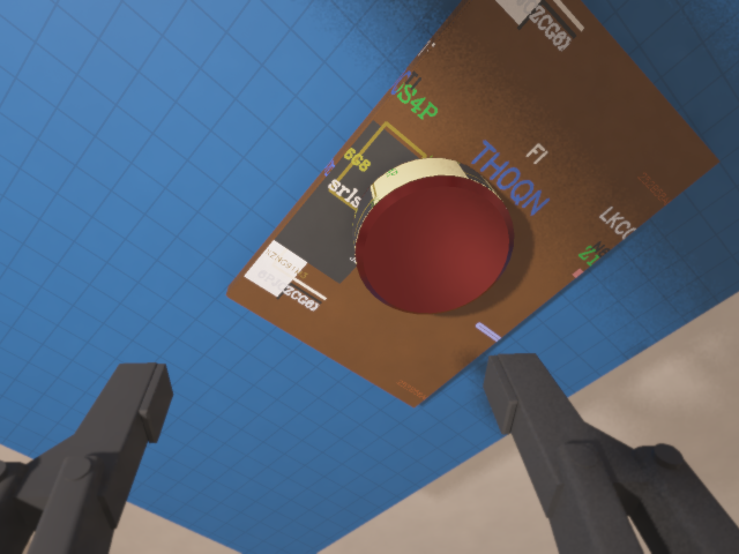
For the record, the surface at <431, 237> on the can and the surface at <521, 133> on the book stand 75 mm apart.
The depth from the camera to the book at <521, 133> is 274 mm.
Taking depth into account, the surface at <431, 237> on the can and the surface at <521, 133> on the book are 75 mm apart.
